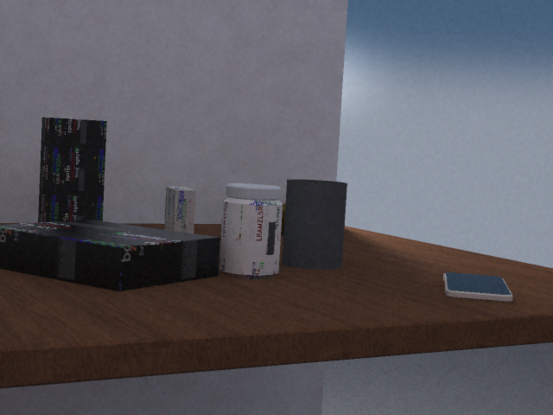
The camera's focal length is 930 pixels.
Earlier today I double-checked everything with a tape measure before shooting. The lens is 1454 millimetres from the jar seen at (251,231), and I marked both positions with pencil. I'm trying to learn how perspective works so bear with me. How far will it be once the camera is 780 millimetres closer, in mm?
674 millimetres
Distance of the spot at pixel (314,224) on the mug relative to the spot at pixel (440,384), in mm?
3873 millimetres
